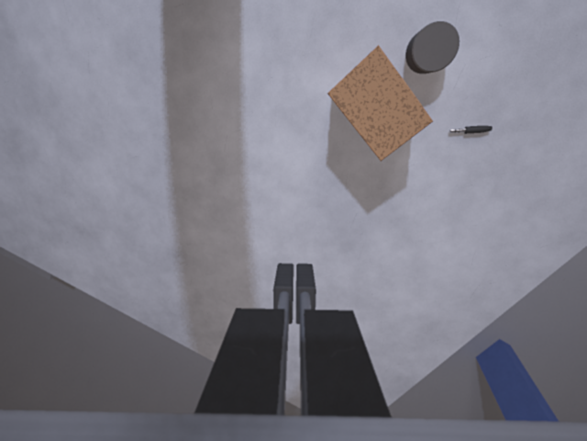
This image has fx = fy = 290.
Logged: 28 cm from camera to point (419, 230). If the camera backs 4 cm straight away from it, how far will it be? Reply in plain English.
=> It works out to 32 cm.
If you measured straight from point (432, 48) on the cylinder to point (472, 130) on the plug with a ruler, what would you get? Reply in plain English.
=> It comes to 7.4 cm.
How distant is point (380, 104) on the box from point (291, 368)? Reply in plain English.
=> It comes to 33.7 cm.
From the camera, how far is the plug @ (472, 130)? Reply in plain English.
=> The camera is 23.4 cm from the plug @ (472, 130).
